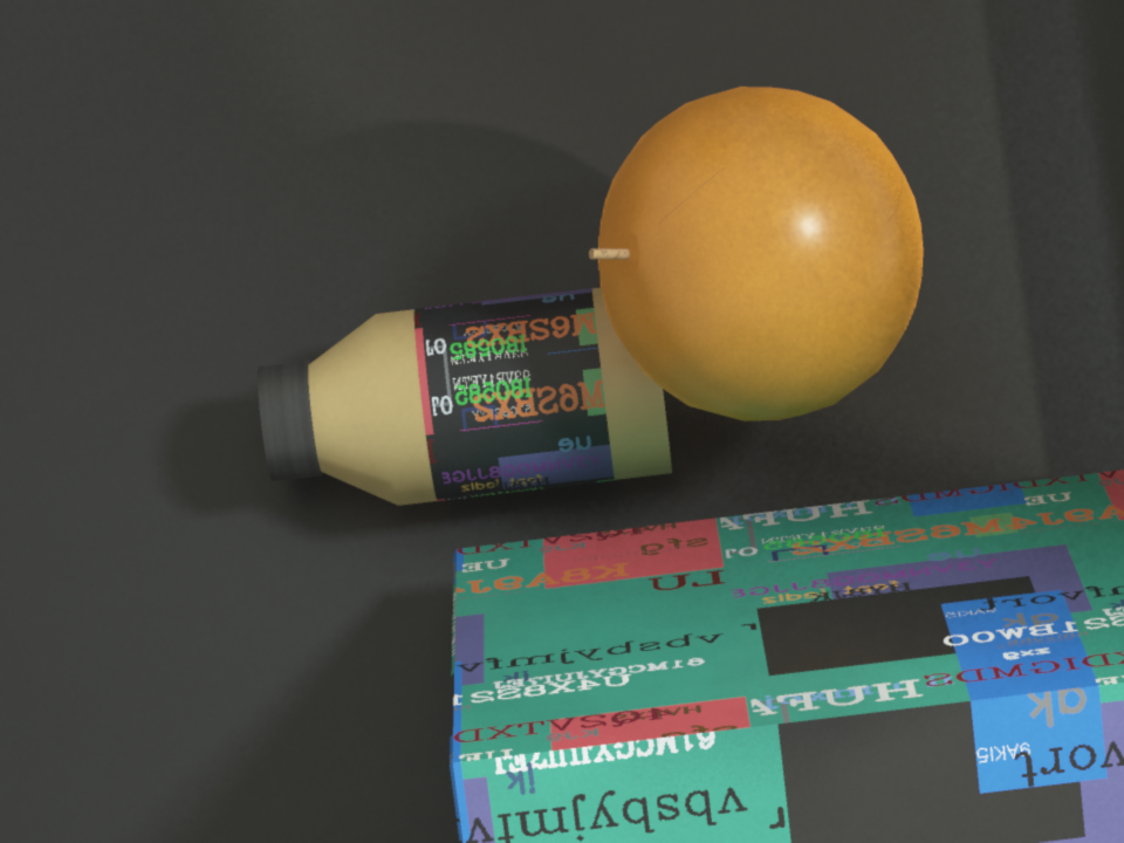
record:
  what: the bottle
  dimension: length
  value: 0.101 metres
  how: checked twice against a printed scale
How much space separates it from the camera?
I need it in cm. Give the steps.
Physical span ≈ 10.1 cm (your figure)
Endpoints: (261, 424), (649, 378)
Span in the image = √((649 - 261)² + (424 - 378)²) = 391 px
Focal length ≈ 4670 px
Distance from the camera = focal length · physical span / span in the image = 4670 · 10.1 / 391 = 120.6 cm
